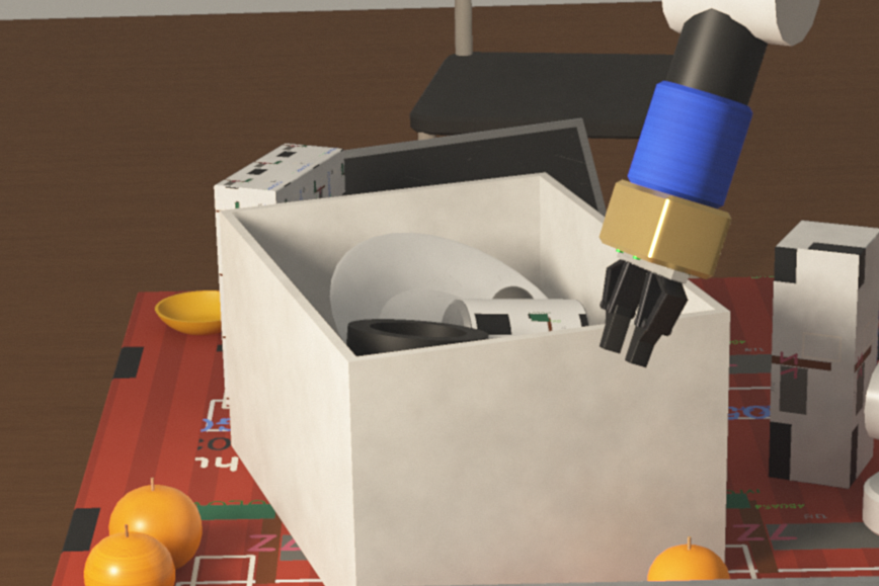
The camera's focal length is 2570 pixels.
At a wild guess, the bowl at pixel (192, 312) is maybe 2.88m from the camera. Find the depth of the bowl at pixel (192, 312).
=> ~2.63m.
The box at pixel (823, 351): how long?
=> ~0.22m.
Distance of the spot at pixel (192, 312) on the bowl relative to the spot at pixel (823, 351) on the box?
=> ~0.74m.
